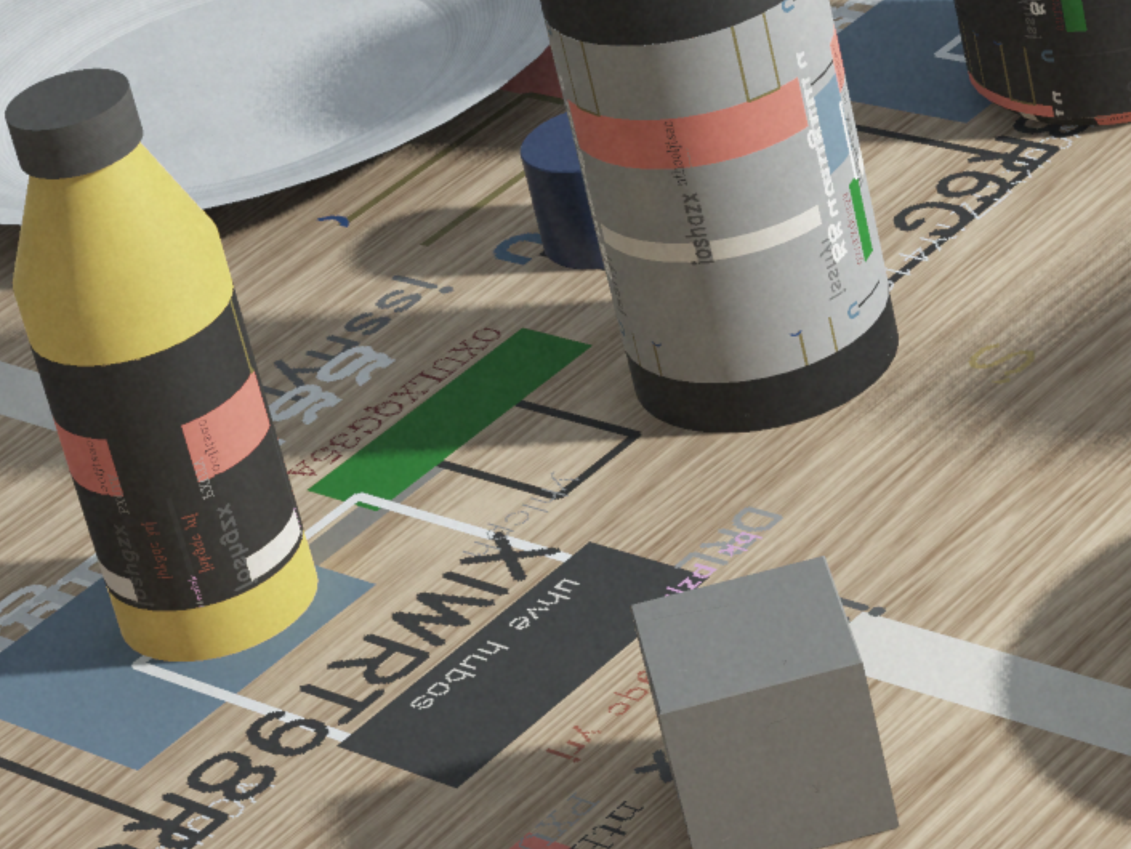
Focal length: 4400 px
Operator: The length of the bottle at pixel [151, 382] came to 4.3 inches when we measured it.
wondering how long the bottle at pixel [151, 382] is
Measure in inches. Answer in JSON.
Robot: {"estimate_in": 4.3}
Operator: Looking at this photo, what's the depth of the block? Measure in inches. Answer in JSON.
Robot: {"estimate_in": 27}
